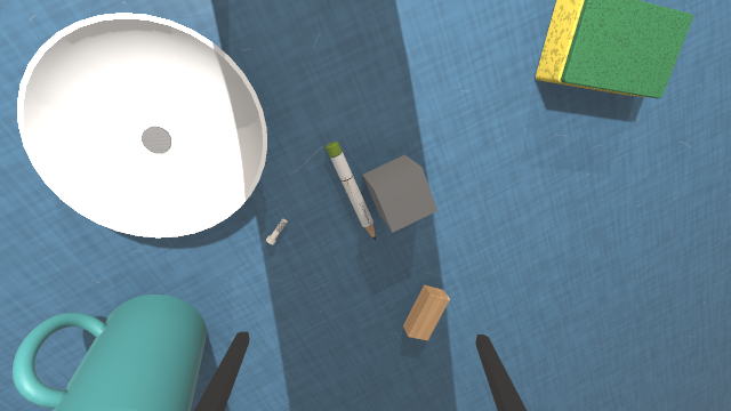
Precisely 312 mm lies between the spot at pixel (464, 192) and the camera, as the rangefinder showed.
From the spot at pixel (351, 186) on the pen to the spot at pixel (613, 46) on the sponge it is 202 mm.
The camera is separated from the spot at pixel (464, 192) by 312 mm.
